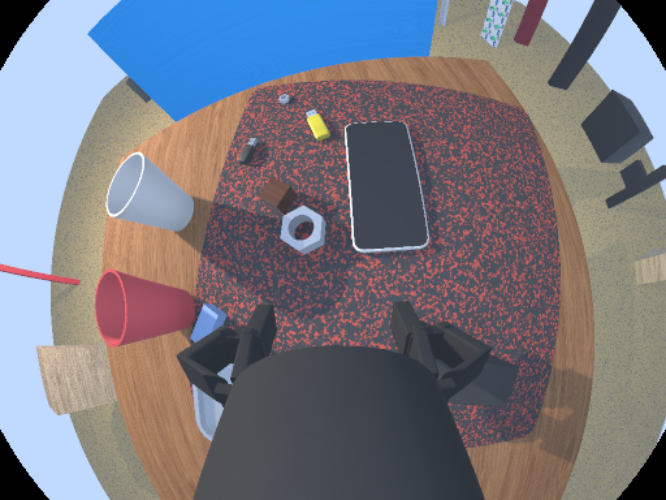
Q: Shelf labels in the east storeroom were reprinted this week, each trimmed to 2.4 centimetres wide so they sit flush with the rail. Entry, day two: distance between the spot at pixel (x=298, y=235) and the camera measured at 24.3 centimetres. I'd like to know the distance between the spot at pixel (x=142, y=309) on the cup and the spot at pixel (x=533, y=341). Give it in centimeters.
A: I get 40 centimetres.
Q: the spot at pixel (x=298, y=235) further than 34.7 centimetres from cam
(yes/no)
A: No
